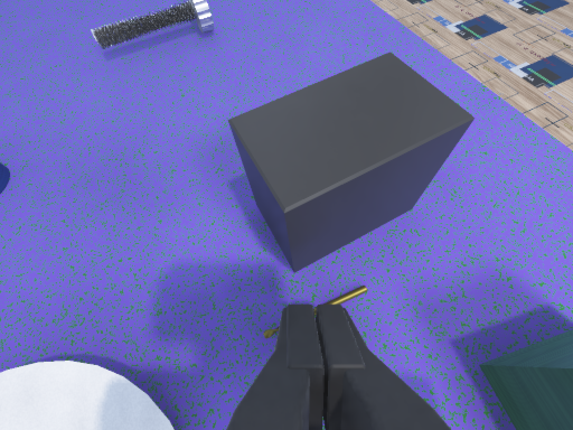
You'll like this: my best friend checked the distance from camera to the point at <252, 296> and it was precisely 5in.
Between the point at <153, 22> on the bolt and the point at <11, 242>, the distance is 7in.
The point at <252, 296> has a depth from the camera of 5in.
